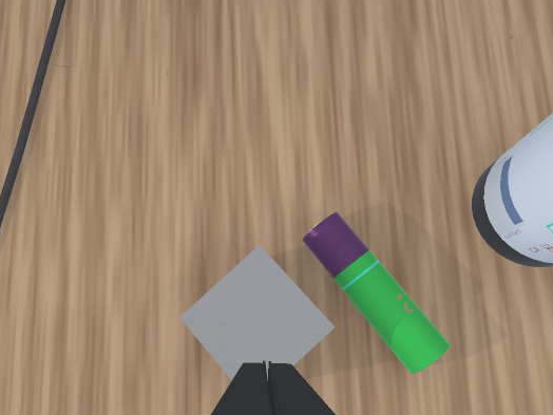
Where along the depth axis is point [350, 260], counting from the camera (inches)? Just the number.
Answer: 7.6
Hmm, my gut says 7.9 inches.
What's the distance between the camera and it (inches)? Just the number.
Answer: 7.6
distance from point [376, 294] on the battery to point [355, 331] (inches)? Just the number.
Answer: 0.9
